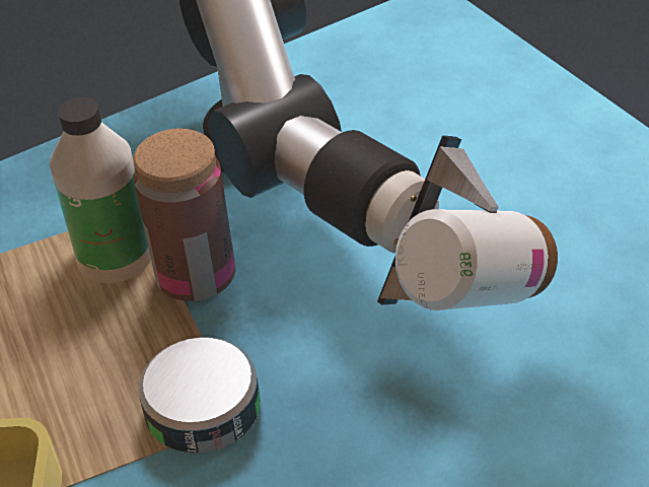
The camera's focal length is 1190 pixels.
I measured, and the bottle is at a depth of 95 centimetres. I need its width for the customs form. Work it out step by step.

Distance from the camera: about 95.0 cm, as given
Endpoints: (59, 199), (132, 181)
Apparent size = sqrt((132 - 59)^2 + (199 - 181)^2) = 75 px
Physical size = distance from the camera * apparent size / focal length = 95.0 * 75 / 1190 = 6.0 cm
